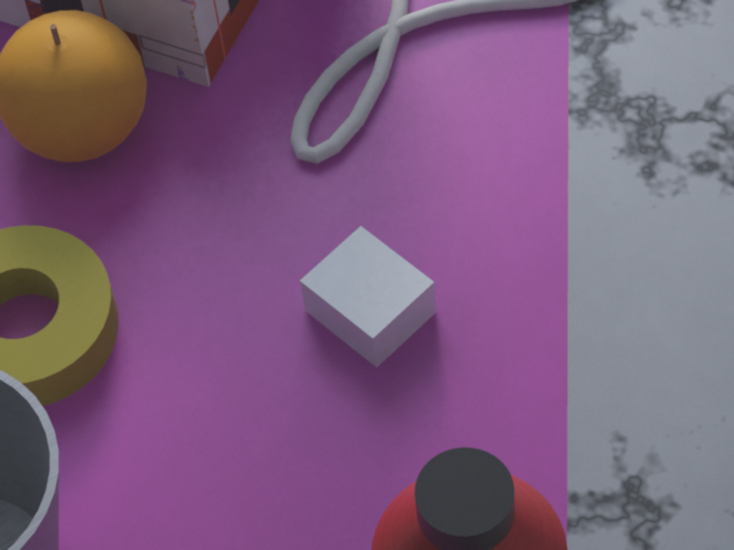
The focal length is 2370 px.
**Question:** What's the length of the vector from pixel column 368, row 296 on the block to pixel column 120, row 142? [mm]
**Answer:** 128

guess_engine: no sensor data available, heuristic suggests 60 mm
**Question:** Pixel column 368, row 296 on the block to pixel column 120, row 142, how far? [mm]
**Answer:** 128

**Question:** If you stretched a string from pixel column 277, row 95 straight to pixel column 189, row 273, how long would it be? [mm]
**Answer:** 91

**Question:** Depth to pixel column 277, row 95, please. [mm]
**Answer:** 970

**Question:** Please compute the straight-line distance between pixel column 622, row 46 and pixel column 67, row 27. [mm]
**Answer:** 226

